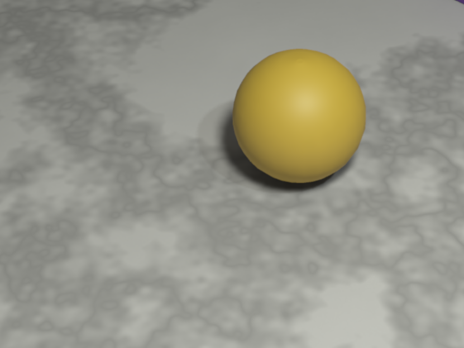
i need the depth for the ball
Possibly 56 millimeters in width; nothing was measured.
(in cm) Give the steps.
Physical size ≈ 6.5 cm
Edges: (232, 115), (366, 115)
Size in the image = 366 - 232 = 134 px
Focal length ≈ 1160 px
Depth = focal length * physical size / size in the image = 1160 * 6.5 / 134 = 56.3 cm
